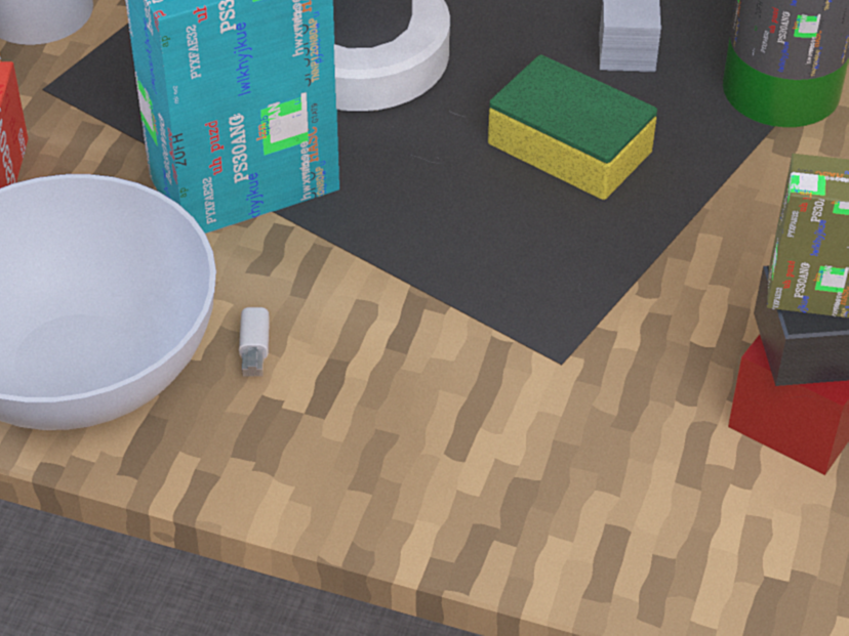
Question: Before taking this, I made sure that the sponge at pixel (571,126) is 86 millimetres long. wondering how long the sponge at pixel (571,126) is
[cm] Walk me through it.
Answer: True size ~ 8.6 cm (given)
So the length is 8.6 cm.
